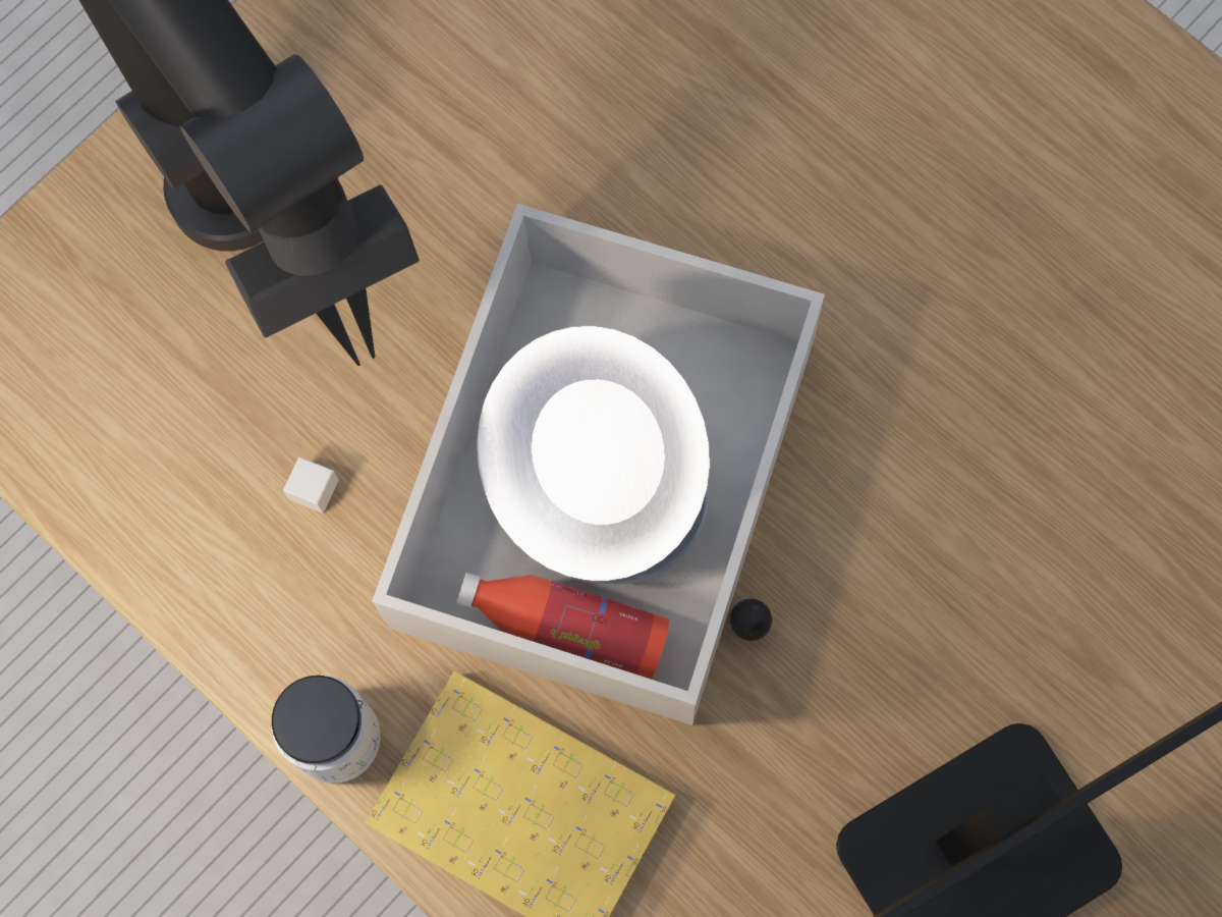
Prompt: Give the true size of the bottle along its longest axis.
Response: approx. 0.19 m

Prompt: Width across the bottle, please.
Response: approx. 0.06 m

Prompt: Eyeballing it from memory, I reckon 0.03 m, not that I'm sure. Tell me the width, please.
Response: approx. 0.06 m

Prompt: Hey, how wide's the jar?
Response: approx. 0.08 m

